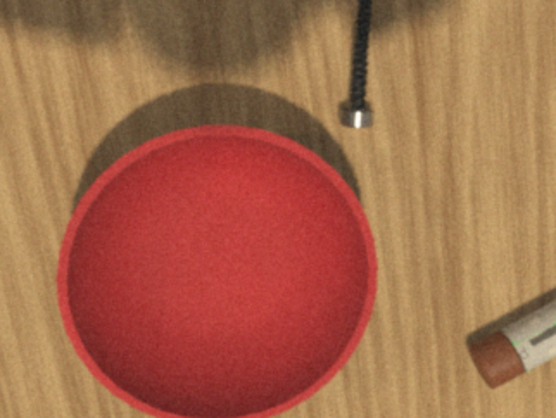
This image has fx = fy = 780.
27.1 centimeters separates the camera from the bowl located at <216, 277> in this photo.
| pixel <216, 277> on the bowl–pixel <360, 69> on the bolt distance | 8.6 centimeters. |
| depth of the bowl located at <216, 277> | 27.1 centimeters. |
